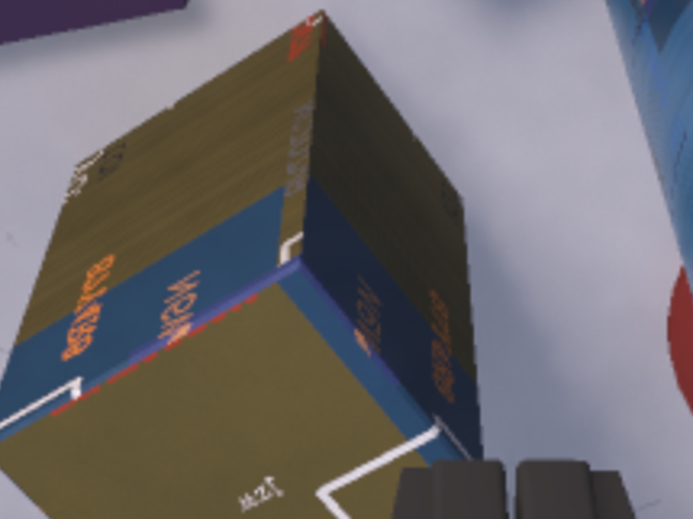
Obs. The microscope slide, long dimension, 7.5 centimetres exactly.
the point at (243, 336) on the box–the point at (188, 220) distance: 3.9 centimetres
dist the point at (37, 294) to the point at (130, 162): 3.8 centimetres
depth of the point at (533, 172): 34.3 centimetres
